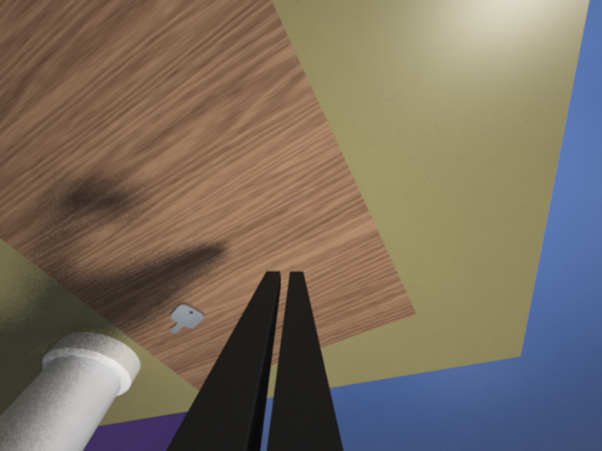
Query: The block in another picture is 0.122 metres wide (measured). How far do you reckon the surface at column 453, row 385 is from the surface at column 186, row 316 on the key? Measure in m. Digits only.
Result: 2.36
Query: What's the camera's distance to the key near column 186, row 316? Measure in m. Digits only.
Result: 0.247
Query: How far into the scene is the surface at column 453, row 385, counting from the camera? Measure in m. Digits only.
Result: 1.878
